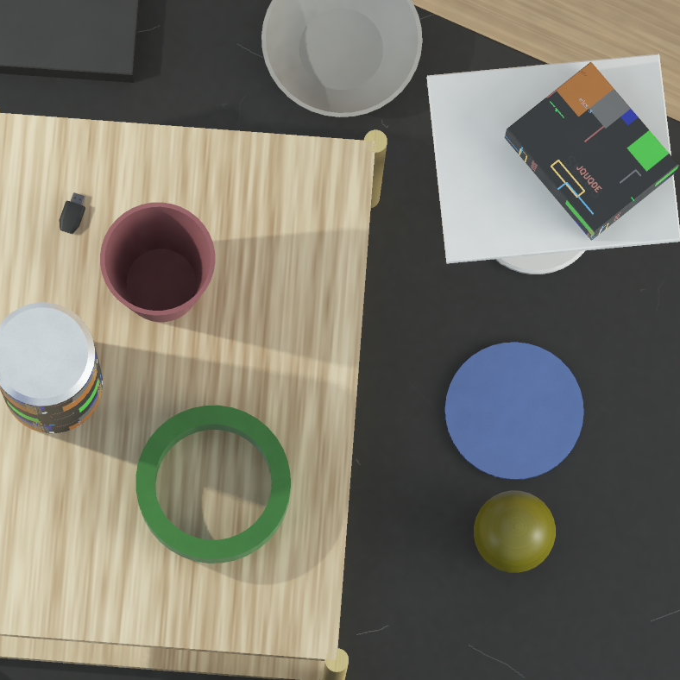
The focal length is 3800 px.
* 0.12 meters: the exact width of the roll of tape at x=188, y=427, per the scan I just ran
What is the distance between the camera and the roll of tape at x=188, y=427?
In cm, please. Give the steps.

Physical size = 12.0 cm, as given
Endpoints: (135, 484), (290, 484)
Apparent size = 290 - 135 = 155 px
Distance = focal length * physical size / apparent size = 3800 * 12.0 / 155 = 294.2 cm
